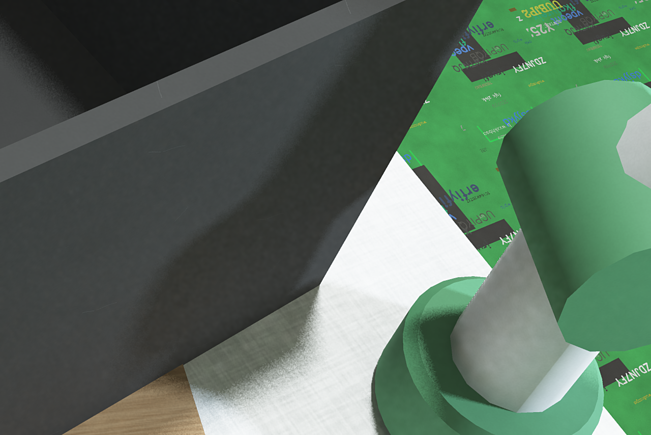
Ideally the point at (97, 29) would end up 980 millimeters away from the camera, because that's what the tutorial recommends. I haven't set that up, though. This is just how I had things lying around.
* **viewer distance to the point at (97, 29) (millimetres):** 657
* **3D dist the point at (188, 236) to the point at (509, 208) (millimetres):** 1546
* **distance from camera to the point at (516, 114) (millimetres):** 2138
